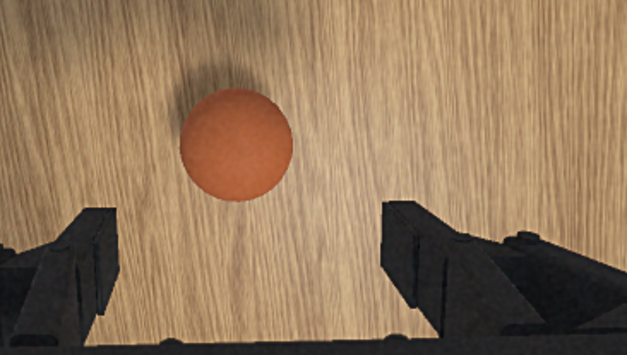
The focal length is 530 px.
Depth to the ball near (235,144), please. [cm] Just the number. 22.8
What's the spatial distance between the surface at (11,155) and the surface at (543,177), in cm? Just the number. 29.1
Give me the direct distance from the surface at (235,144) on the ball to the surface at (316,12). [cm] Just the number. 9.1
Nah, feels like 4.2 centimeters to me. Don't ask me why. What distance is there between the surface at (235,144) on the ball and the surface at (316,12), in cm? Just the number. 9.1
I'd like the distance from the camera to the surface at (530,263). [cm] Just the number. 12.9
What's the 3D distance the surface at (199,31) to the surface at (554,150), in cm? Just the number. 20
